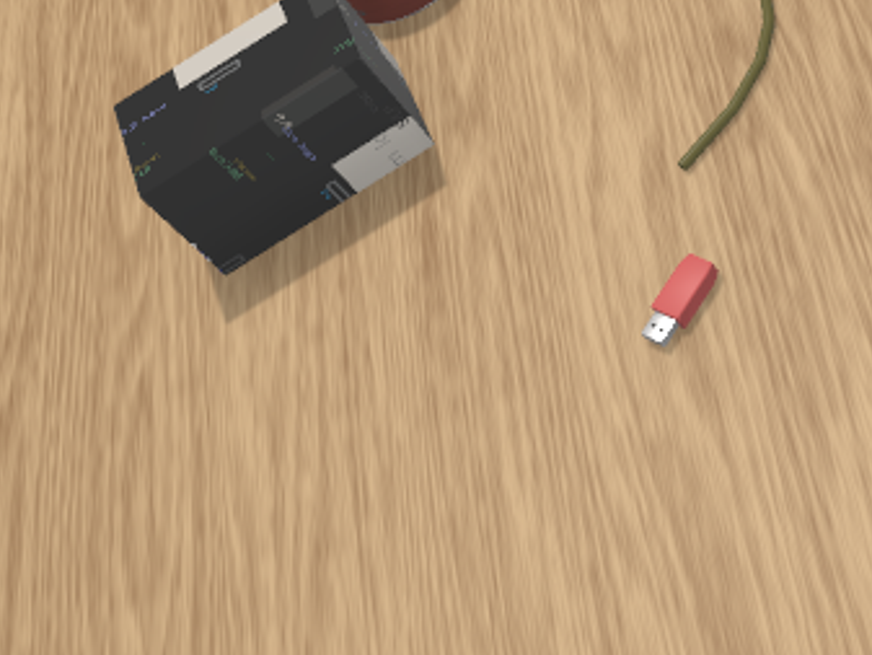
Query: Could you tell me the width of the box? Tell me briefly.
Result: Around 0.137 m across.
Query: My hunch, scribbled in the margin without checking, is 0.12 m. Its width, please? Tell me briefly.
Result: About 0.137 m across.
